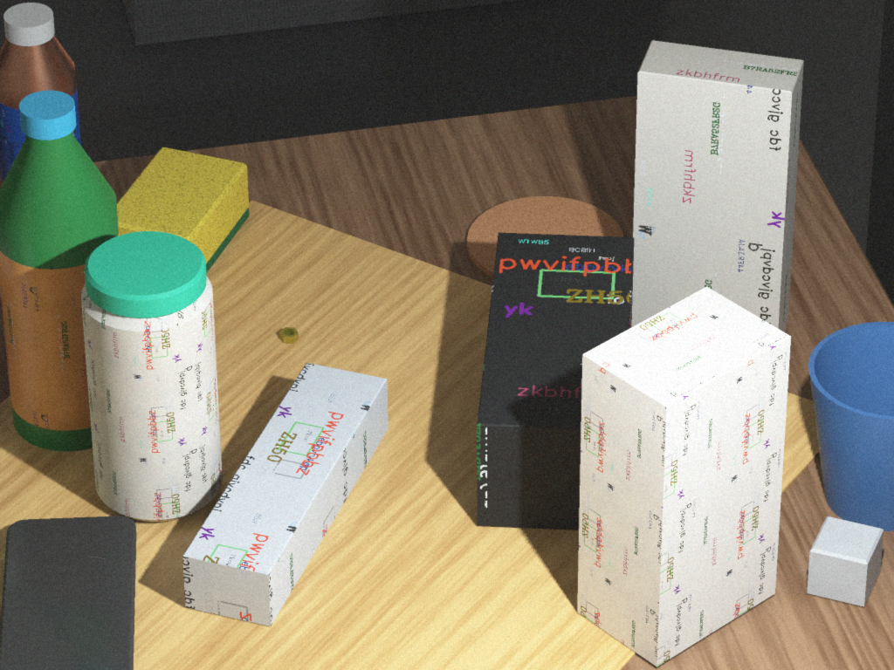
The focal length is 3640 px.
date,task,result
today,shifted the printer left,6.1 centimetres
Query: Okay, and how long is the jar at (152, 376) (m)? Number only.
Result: 0.16
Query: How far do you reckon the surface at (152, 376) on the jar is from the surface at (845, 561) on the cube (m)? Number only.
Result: 0.38
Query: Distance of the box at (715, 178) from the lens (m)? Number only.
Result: 2.08
